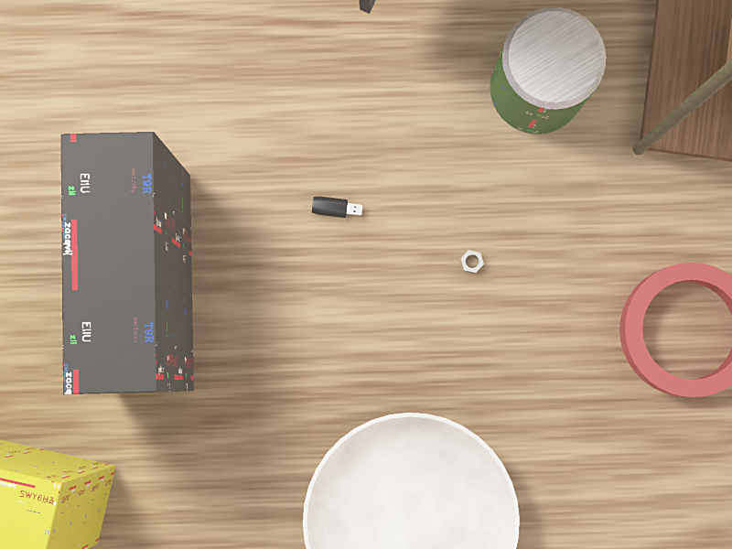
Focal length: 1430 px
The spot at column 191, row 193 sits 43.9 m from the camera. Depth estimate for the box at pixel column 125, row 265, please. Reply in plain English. The depth is 36.1 inches.
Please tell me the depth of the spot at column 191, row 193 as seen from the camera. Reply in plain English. I think there's been a mix-up: it looks like 43.9 inches, not 43.9 m.
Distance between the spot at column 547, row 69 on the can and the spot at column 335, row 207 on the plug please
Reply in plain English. Roughly 7.9 inches.
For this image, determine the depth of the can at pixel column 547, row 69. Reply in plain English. Maybe 39.8 inches.
